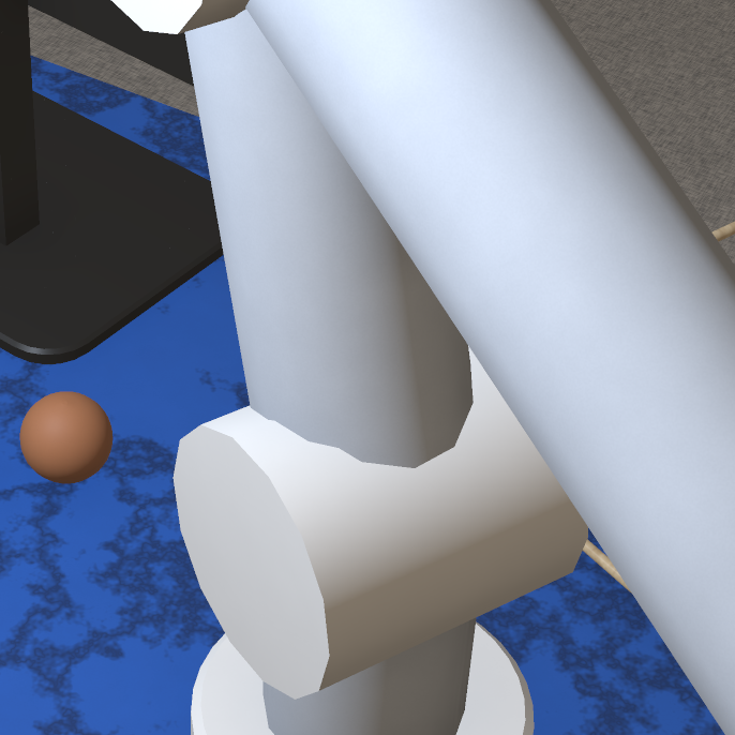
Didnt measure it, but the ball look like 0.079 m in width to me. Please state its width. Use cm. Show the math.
Depth ≈ 105.9 cm
Endpoints: (34, 405), (98, 469)
Size in pixels = √((98 − 34)² + (469 − 405)²) = 91 px
Focal length ≈ 2300 px
Physical size = depth × size in pixels / focal length = 105.9 × 91 / 2300 = 4.2 cm
